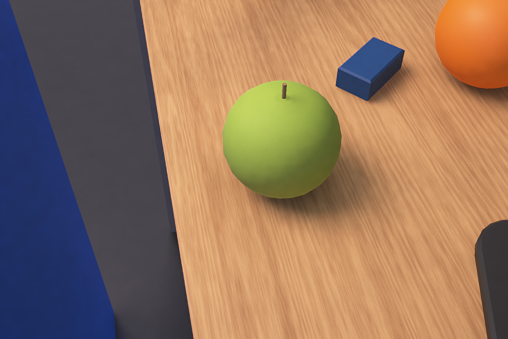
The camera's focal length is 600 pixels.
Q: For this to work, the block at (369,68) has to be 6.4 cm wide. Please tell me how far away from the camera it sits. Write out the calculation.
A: Actual size: about 3.2 cm
Edge pixels: (355, 53), (385, 83)
Size in pixels = sqrt((385 - 355)^2 + (83 - 53)^2) = 42 px
Depth = focal length * actual size / size in pixels = 600 * 3.2 / 42 = 45.7 cm
